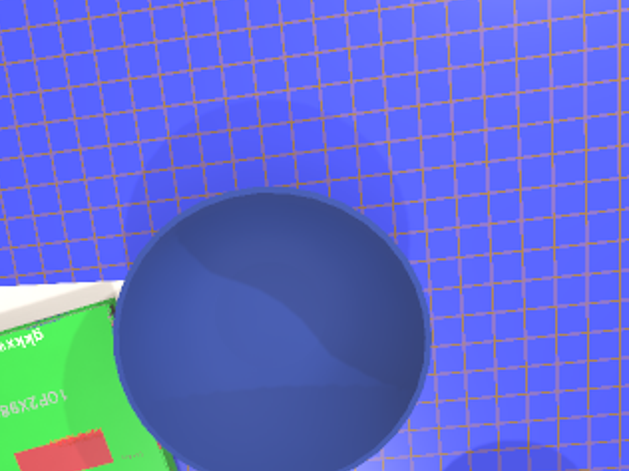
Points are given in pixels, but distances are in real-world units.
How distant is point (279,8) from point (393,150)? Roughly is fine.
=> 9 cm
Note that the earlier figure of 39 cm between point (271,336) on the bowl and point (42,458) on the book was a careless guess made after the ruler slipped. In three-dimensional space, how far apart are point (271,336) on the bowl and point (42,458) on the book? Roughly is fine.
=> 15 cm
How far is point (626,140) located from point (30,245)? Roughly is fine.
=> 33 cm
